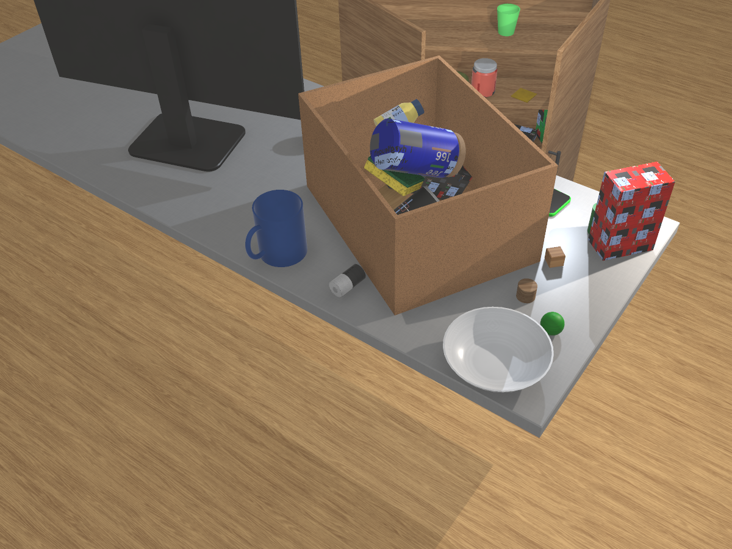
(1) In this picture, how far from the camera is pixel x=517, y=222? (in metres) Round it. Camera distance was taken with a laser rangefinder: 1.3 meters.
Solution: Depth: 1.3 meters.
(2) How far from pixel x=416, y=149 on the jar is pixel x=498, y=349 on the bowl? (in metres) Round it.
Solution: It comes to 0.3 meters.
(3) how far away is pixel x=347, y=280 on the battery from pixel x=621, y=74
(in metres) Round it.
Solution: 2.4 meters
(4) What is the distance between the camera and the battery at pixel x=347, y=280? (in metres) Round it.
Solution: Depth: 1.3 meters.
